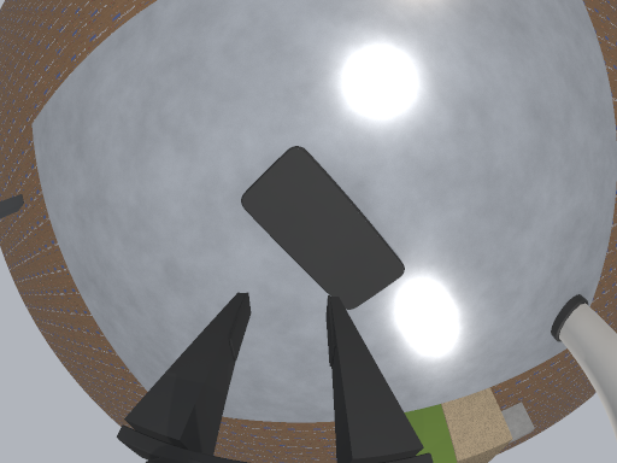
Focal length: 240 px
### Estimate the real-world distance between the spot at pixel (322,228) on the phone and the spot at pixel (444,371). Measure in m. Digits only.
0.289

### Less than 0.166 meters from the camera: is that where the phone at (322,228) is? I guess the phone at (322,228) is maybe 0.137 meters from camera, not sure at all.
no

